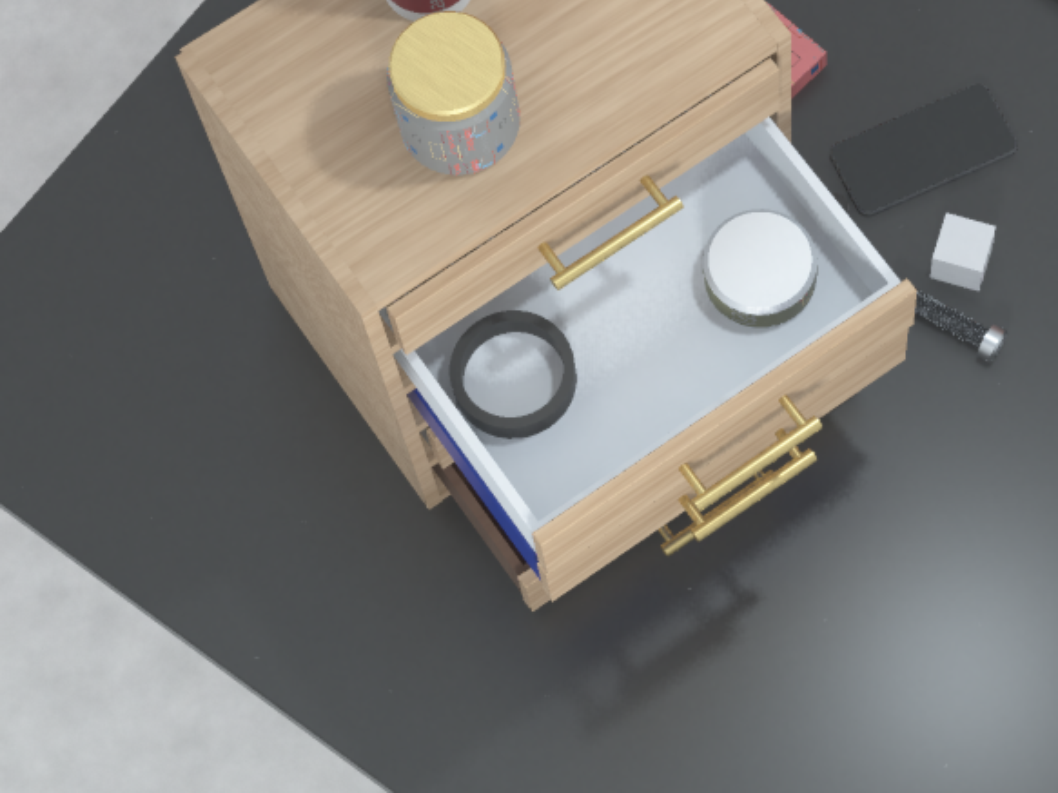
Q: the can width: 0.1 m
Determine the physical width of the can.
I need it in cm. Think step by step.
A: True size ≈ 10.0 cm (your figure)
So the width is 10.0 cm.
